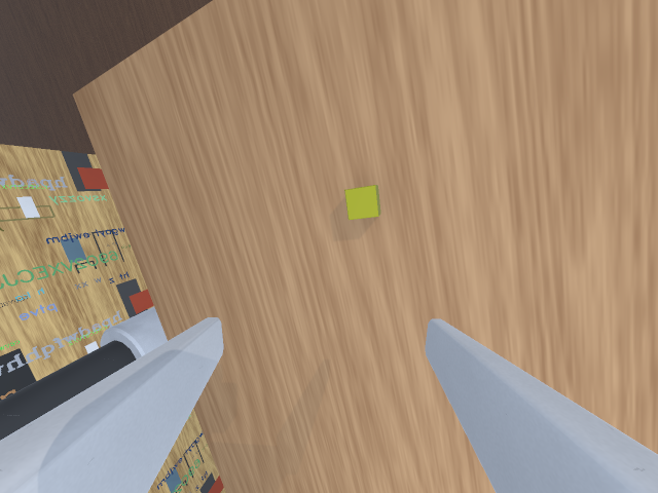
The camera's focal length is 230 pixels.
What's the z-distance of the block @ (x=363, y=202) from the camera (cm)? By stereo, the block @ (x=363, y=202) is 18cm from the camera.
18cm.
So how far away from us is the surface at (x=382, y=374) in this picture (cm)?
Approximately 24cm.
